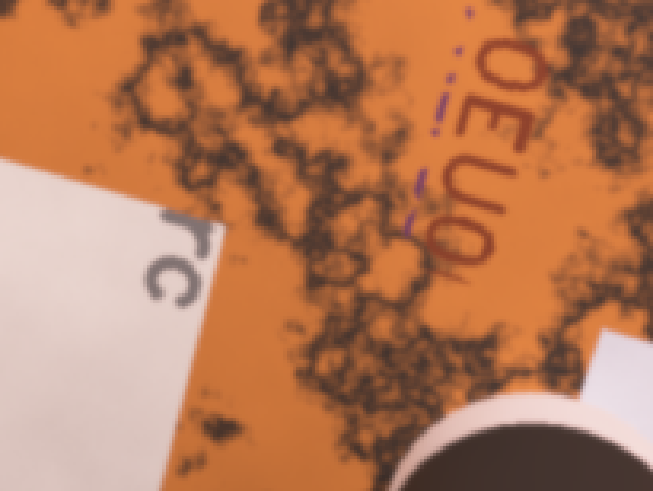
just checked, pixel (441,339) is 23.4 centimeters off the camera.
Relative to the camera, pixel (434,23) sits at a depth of 21.8 centimeters.
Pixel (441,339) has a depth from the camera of 23.4 centimeters.
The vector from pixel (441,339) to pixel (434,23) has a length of 6.5 centimeters.
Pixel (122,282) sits 24.2 centimeters from the camera.
